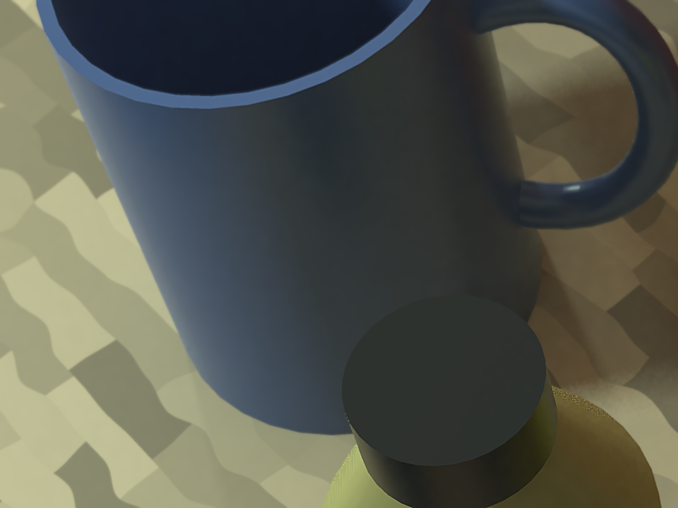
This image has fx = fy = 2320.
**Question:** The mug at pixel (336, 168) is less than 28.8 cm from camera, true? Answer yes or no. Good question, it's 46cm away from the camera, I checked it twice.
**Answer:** no

